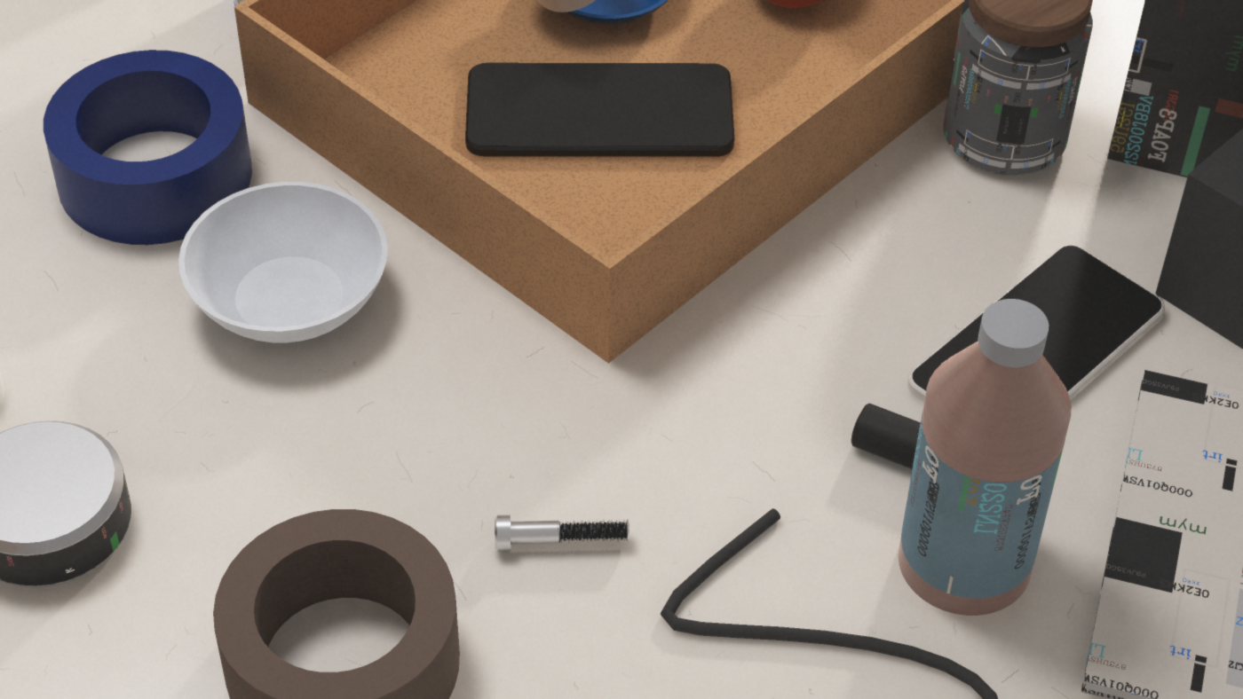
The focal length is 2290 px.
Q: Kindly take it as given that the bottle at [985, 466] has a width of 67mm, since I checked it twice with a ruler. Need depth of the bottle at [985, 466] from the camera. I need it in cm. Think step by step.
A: Actual size = 6.7 cm, as given
Edge pixels: (917, 439), (1057, 473)
Apparent size = sqrt((1057 - 917)^2 + (473 - 439)^2) = 144 px
Distance = focal length * actual size / apparent size = 2290 * 6.7 / 144 = 106.5 cm
